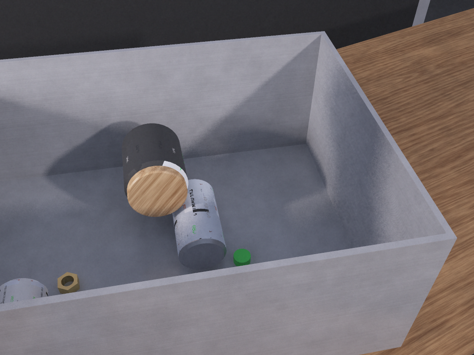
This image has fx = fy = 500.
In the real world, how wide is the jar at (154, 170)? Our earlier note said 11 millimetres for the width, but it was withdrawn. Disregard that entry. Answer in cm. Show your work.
Distance ≈ 67.1 cm
Endpoints: (123, 172), (185, 168)
Apparent size = sqrt((185 - 123)^2 + (172 - 168)^2) = 62 px
Physical size = distance * apparent size / focal length = 67.1 * 62 / 500 = 8.3 cm
